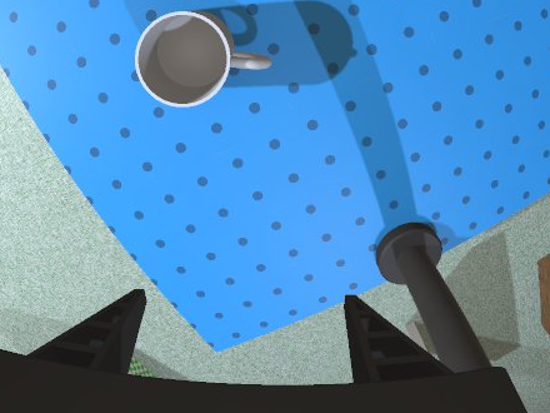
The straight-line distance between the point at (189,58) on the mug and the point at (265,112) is 0.099 m.
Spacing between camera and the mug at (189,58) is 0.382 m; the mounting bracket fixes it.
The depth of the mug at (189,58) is 0.382 m.
